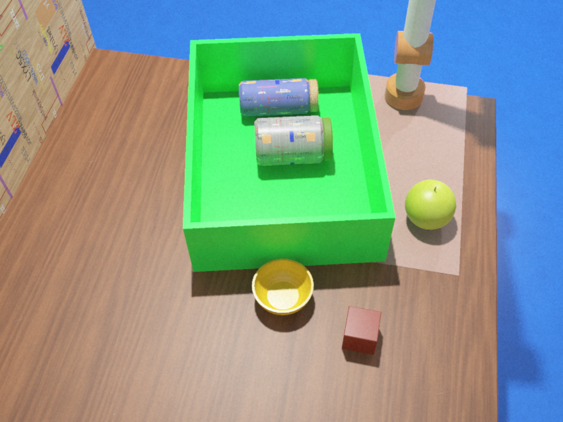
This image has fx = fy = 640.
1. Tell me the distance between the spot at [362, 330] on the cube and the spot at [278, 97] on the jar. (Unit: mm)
459 mm
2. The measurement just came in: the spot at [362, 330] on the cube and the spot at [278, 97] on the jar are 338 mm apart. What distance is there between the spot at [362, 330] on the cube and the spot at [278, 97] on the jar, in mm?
338 mm
